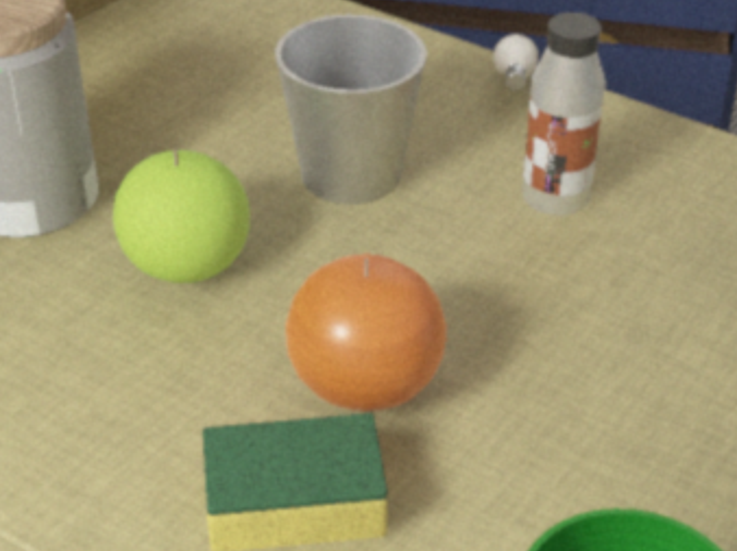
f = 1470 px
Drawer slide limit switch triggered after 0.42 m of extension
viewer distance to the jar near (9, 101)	0.83 m
